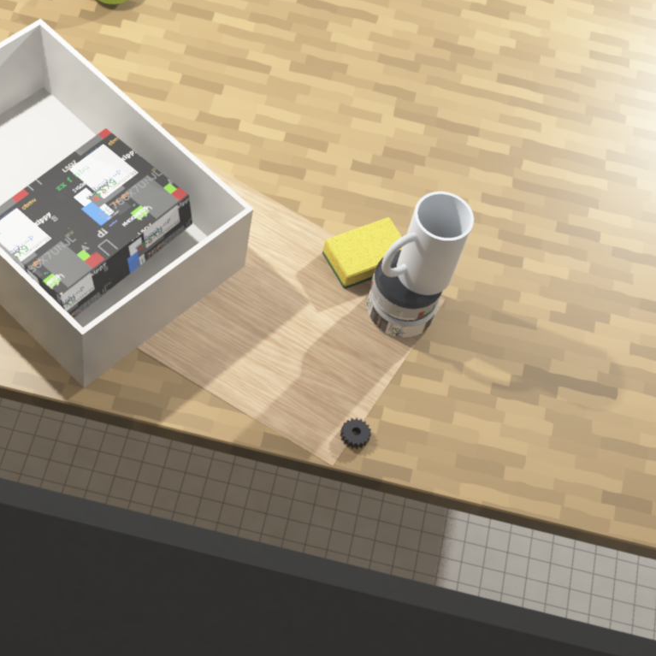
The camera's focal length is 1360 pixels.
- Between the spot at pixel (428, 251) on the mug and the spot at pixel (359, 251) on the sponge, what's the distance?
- Around 0.16 m.
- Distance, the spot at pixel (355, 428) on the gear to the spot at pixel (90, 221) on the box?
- Around 0.39 m.
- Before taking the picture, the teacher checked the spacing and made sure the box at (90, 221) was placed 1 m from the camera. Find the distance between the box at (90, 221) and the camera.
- 1 m.
